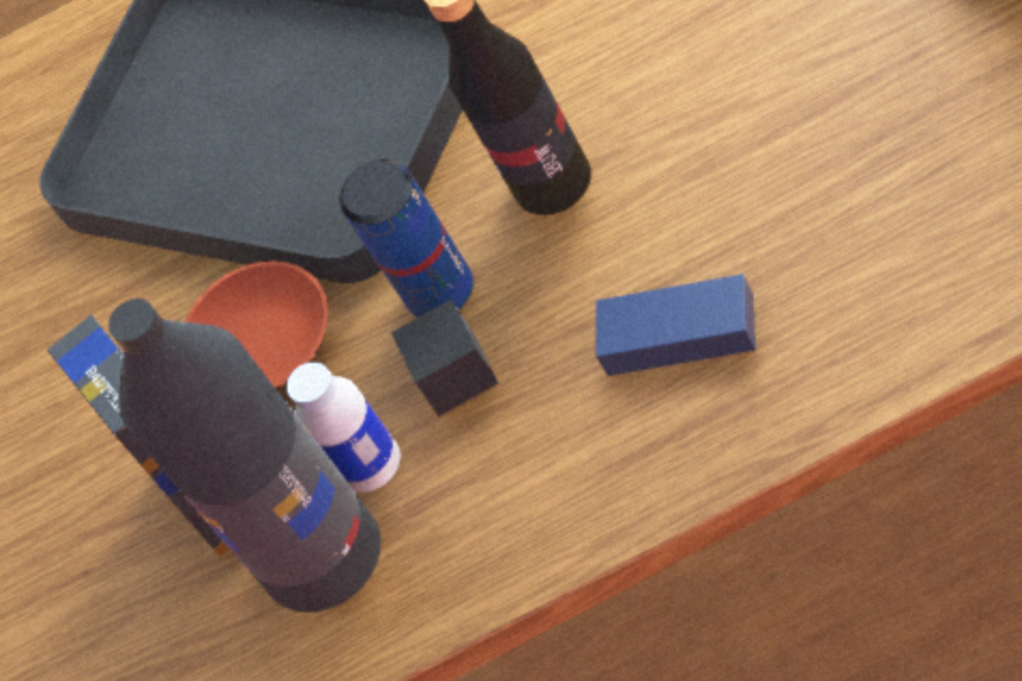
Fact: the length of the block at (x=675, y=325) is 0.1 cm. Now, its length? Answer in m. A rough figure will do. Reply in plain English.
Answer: 0.1 cm can't be right. It looks like about 0.1 meters.
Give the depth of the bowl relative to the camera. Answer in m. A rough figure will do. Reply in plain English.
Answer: The depth is 2.3 meters.
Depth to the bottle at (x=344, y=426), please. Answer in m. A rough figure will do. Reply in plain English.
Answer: It's roughly 2.1 meters from the lens.
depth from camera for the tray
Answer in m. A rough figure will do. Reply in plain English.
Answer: I'd estimate 2.4 meters.
